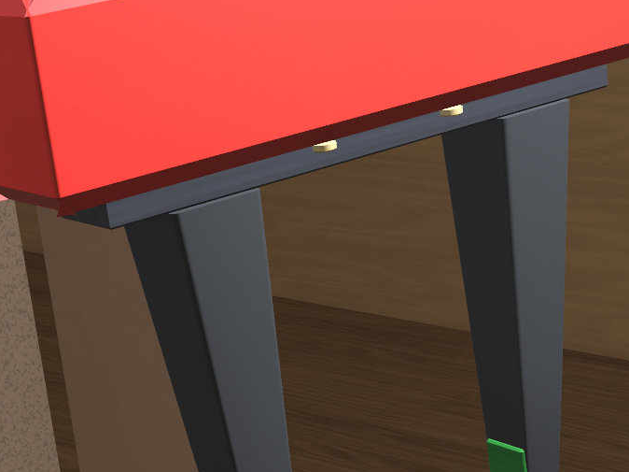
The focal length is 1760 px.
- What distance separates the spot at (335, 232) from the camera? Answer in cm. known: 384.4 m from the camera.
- About 384.4 cm, going by the photo. Is 384.4 m a typo?
